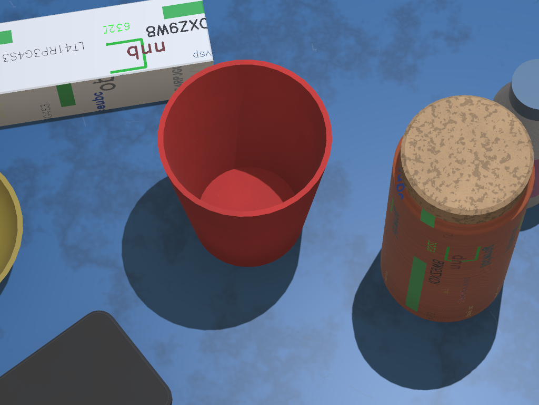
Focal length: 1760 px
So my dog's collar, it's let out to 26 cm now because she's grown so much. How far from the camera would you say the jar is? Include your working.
True size: about 6.9 cm
Endpoints: (388, 194), (521, 223)
Apparent size = sqrt((521 - 388)^2 + (223 - 194)^2) = 136 px
Distance = focal length * true size / apparent size = 1760 * 6.9 / 136 = 89.3 cm
